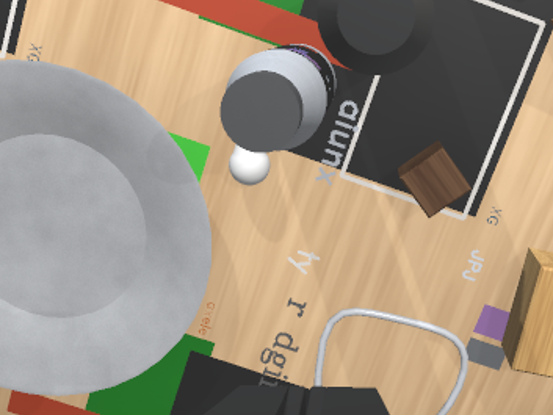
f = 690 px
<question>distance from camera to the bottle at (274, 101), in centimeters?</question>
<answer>About 25.7 cm.</answer>
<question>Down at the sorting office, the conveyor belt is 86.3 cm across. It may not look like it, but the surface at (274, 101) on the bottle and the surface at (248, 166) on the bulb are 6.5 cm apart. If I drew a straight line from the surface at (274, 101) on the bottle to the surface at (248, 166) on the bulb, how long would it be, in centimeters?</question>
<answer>6.5 cm.</answer>
